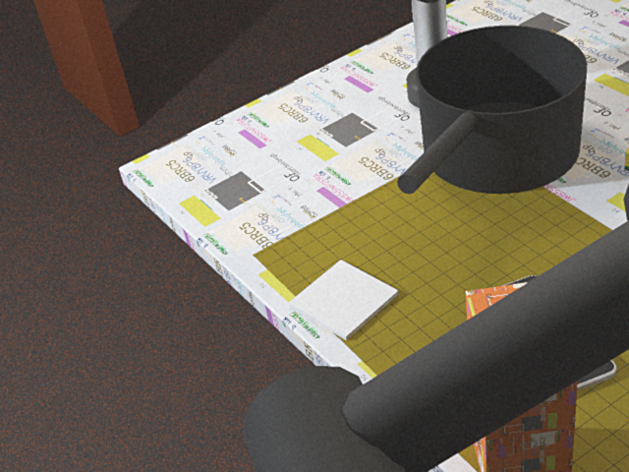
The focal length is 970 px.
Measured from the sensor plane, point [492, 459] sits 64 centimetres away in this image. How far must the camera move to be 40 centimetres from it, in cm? 24 centimetres
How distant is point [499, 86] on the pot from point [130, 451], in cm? 81.7 centimetres
